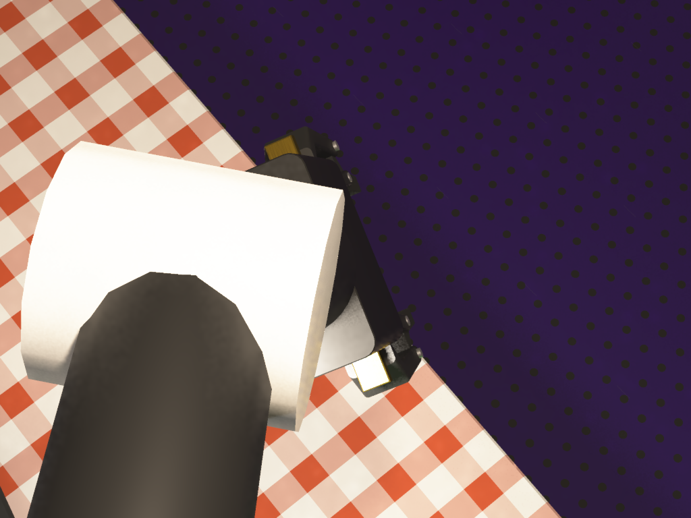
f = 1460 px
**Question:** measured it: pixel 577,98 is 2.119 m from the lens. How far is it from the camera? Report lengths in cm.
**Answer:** 211.9 cm.

